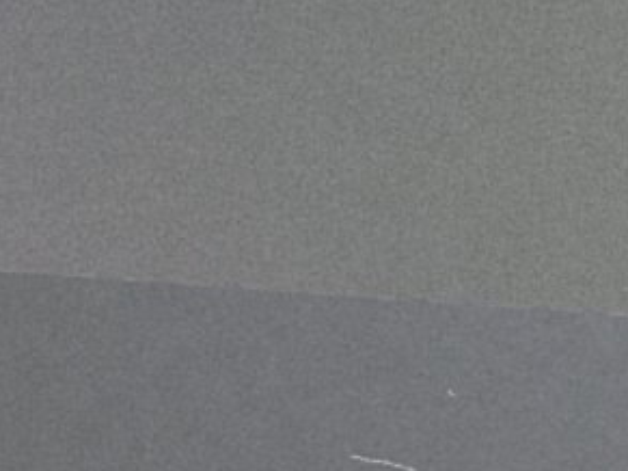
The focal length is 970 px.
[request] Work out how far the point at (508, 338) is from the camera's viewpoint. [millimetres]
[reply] The point at (508, 338) sits 400 mm from the camera.
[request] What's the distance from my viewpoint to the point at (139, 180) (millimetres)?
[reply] The point at (139, 180) is at a depth of 1573 mm.
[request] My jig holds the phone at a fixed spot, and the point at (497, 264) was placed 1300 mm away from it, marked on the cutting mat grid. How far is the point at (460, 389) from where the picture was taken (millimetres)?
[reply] The point at (460, 389) has a depth from the camera of 399 mm.
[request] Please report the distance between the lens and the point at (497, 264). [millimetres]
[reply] The distance from the camera to the point at (497, 264) is 1300 mm.
